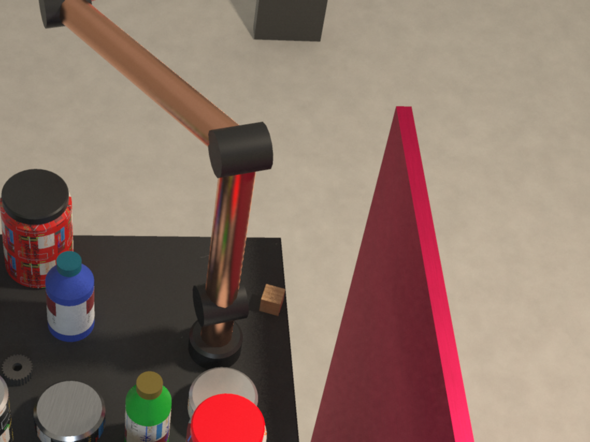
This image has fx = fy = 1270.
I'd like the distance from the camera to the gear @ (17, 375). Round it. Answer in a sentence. The camera sees the gear @ (17, 375) at a depth of 1.6m.
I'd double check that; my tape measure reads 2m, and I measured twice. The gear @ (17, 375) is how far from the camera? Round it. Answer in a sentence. The distance between the lens and the gear @ (17, 375) is 2m.
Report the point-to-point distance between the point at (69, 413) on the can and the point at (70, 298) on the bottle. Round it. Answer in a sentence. The segment joining the point at (69, 413) on the can and the point at (70, 298) on the bottle has a length of 0.2m.
